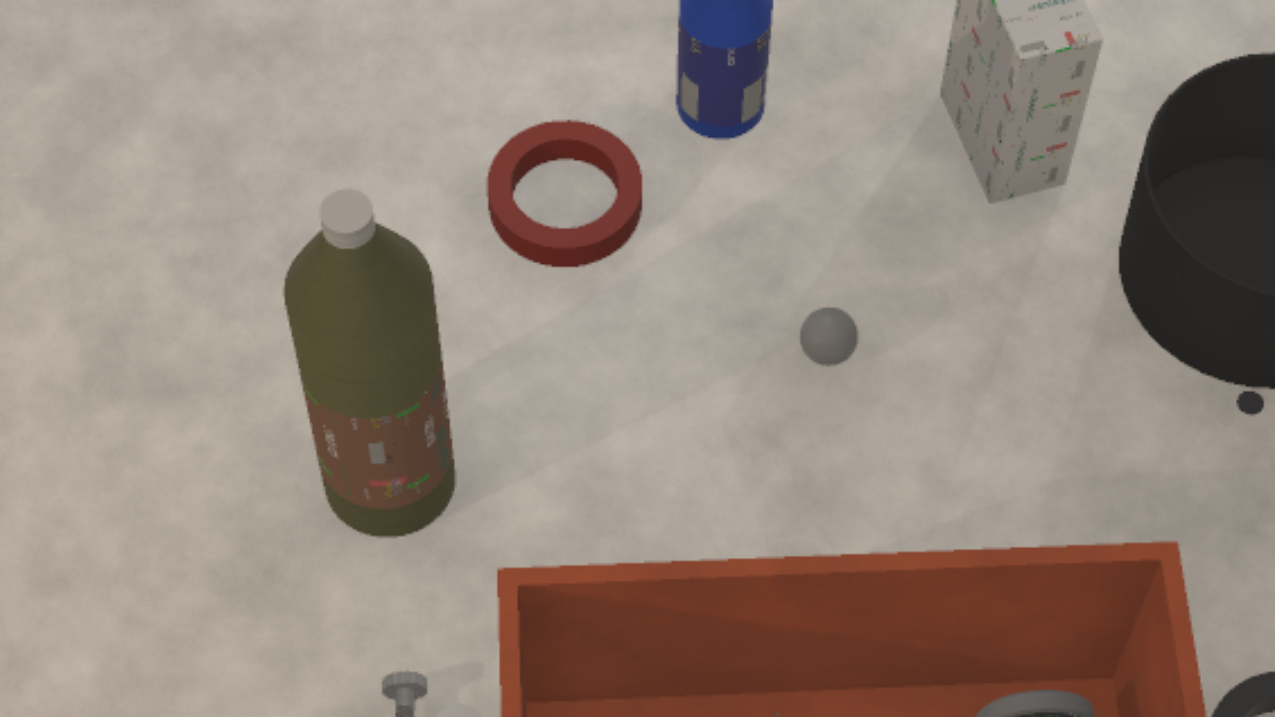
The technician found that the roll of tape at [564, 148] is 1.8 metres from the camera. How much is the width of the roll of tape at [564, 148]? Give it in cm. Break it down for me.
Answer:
Depth ~ 180.0 cm (as stated)
Opposite edges: (489, 193), (640, 193)
Size in pixels = 640 - 489 = 151 px
Focal length ~ 2580 px
Real size = depth * size in pixels / focal length = 180.0 * 151 / 2580 = 10.5 cm
